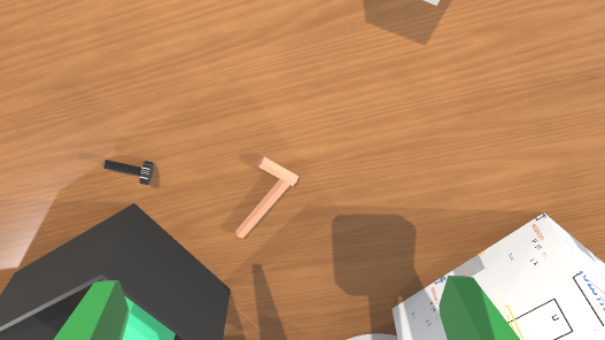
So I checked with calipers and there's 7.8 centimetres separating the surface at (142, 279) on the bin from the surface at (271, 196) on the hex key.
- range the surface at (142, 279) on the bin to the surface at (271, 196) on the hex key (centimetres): 7.8
